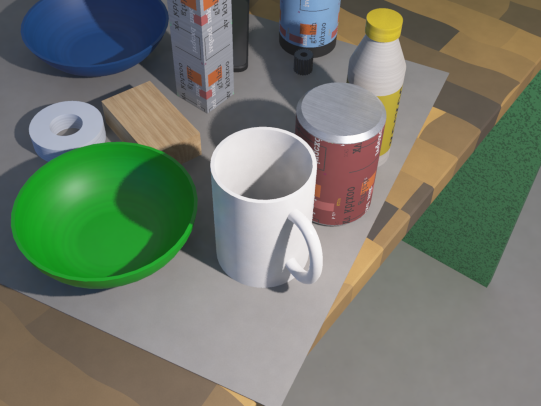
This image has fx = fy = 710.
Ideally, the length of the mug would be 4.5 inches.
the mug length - 5.2 inches
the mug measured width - 3 inches
